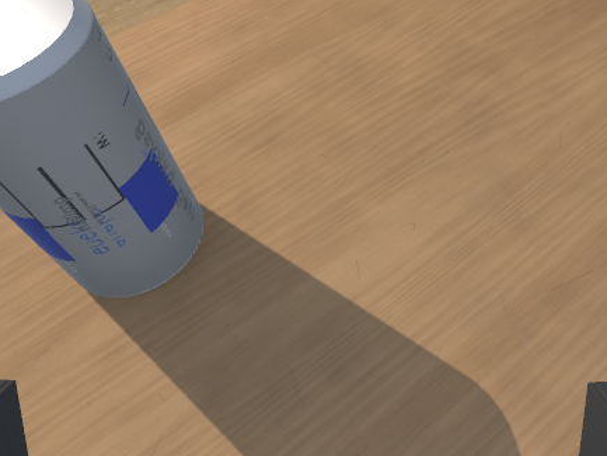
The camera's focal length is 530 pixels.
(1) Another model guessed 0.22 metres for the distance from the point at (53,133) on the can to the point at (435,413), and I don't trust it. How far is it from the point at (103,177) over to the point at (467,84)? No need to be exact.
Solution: 0.21 metres
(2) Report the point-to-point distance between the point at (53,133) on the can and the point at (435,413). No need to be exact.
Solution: 0.16 metres
